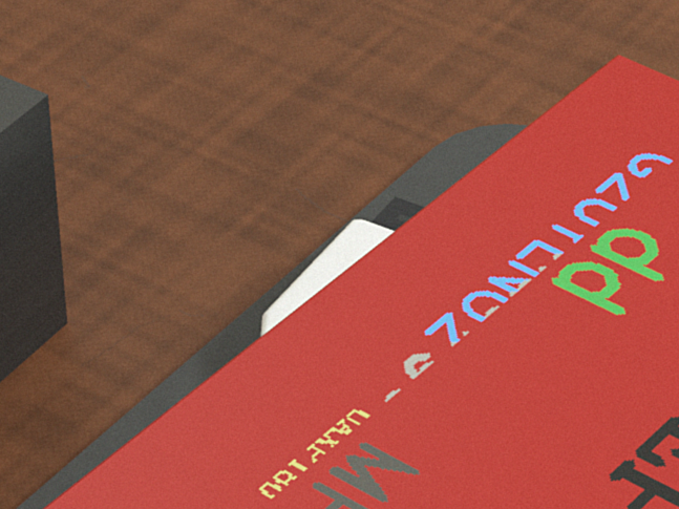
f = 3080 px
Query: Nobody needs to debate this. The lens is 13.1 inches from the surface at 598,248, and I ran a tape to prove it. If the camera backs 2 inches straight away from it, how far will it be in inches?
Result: 15.1 inches
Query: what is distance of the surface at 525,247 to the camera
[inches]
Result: 13.1 inches
